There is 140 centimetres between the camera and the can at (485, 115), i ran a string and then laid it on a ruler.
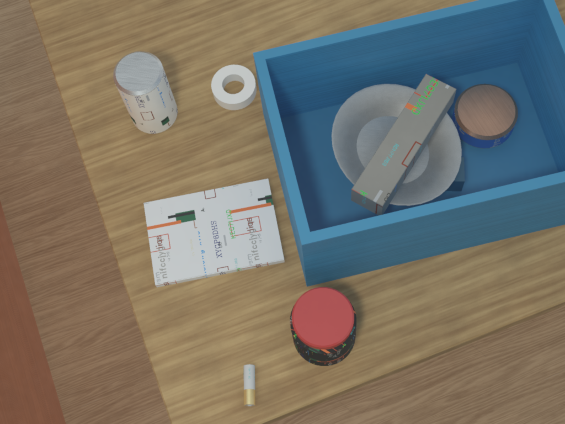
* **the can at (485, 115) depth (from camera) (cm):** 140
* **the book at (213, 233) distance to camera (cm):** 139
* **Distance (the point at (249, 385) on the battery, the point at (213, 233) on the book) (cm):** 23.8
